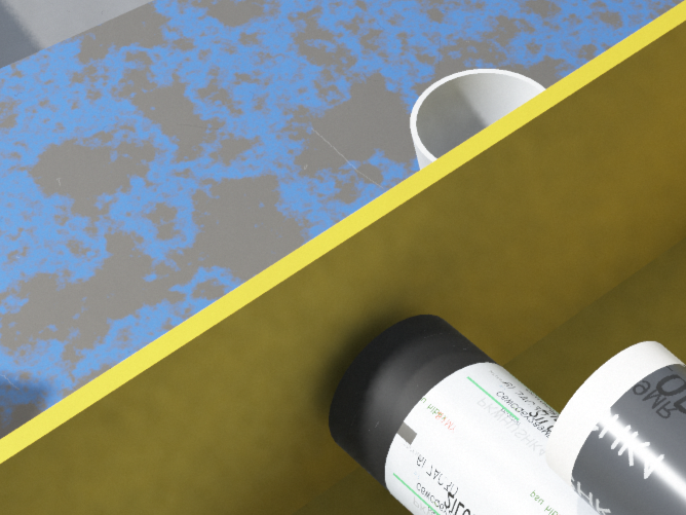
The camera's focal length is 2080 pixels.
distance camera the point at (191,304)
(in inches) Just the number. 43
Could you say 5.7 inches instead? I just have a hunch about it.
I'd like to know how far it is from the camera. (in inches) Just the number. 43
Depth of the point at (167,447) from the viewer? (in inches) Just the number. 35.2
